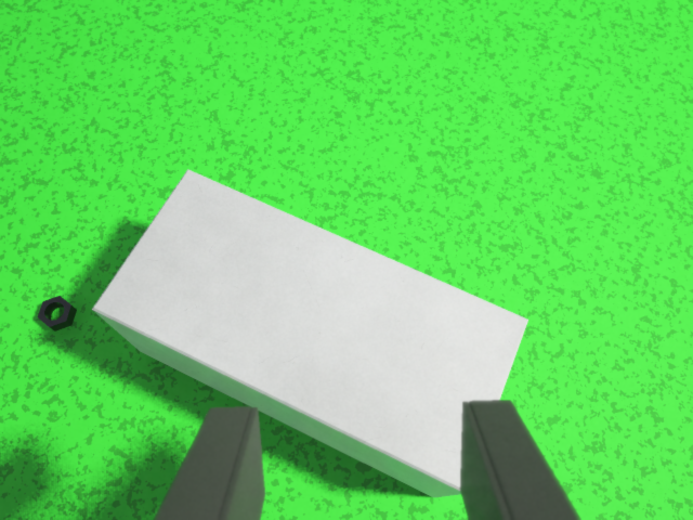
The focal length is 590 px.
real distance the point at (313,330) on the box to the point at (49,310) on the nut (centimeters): 13
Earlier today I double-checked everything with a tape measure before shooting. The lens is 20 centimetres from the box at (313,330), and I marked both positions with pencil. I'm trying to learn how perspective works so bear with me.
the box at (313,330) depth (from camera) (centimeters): 20
